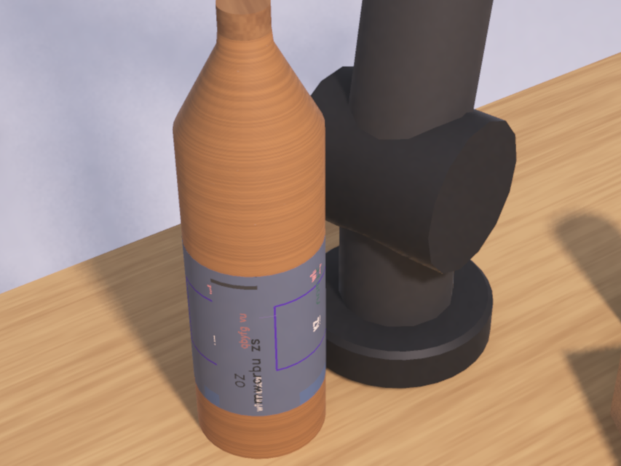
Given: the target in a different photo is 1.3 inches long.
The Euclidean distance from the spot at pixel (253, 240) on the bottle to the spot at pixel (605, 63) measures 25 inches.
